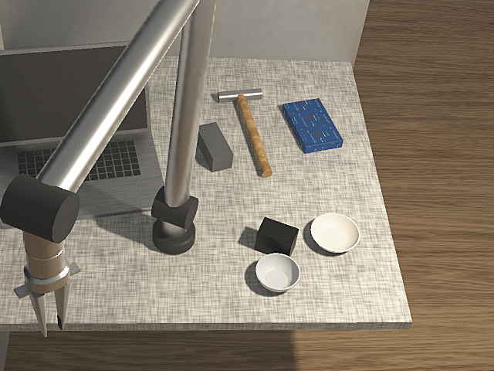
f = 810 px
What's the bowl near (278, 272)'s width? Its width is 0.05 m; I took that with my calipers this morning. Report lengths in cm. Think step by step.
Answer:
True span ~ 5.0 cm (given)
No estimate is needed, so the answer is 5.0 cm.
